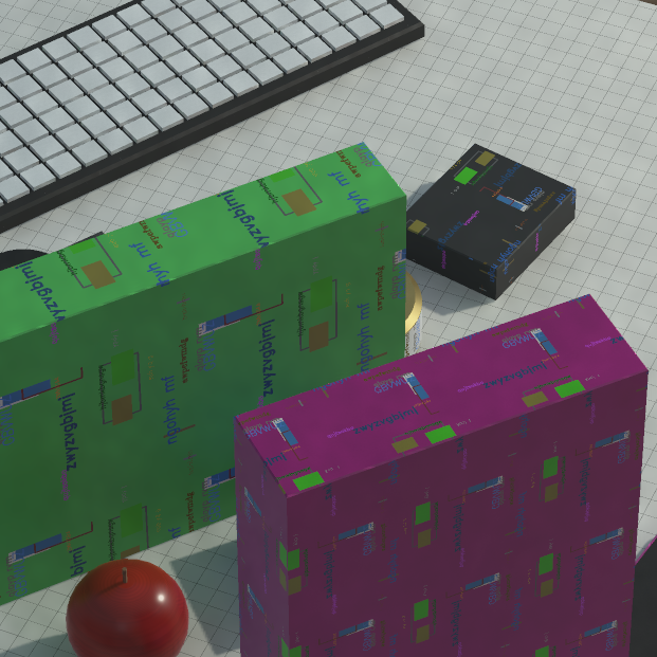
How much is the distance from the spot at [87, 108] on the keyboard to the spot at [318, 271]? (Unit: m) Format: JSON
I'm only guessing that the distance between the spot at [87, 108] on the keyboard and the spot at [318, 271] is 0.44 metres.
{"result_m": 0.37}
